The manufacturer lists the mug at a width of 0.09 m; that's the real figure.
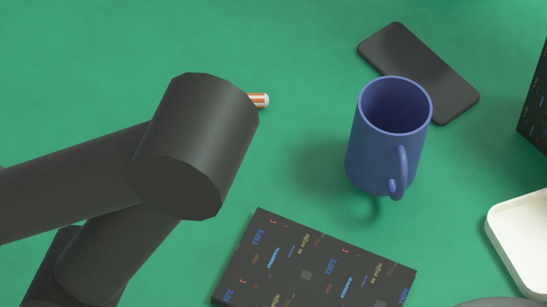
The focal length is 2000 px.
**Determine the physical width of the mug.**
0.09 m

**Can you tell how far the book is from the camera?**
2.42 m

